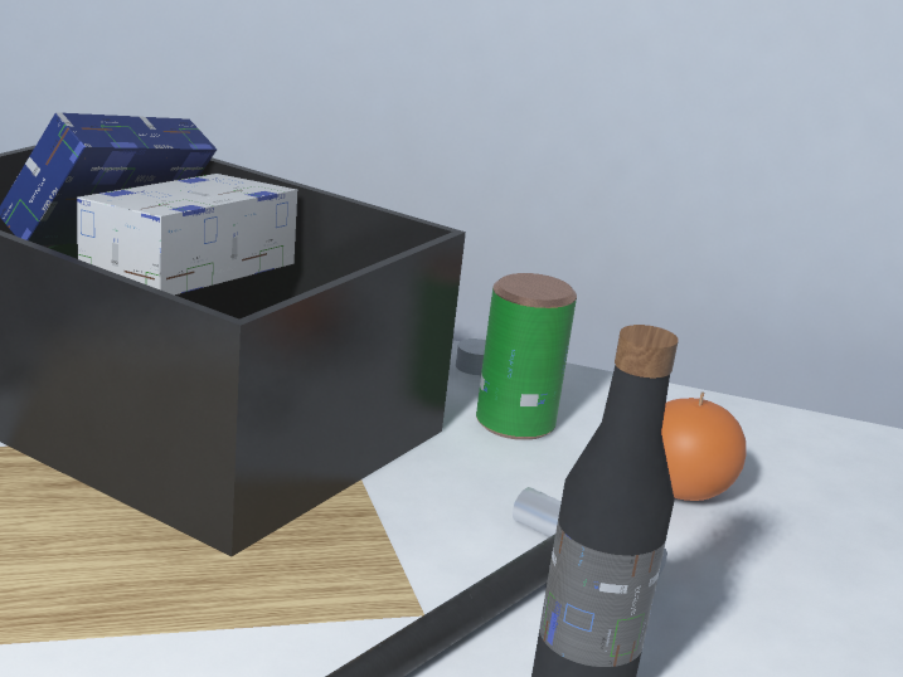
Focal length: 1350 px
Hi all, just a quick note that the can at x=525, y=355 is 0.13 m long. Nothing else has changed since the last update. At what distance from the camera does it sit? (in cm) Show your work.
Physical size = 13.0 cm (given)
Edges: (513, 439), (537, 274)
Apparent size = √((537 − 513)² + (439 − 274)²) = 167 px
Distance from the camera = focal length × physical size / apparent size = 1350 × 13.0 / 167 = 105.1 cm
